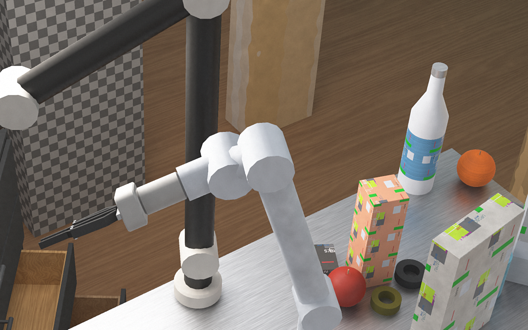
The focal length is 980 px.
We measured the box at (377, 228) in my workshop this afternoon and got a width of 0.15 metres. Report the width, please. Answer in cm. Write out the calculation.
True span ≈ 15.0 cm (given)
No estimate is needed, so the answer is 15.0 cm.
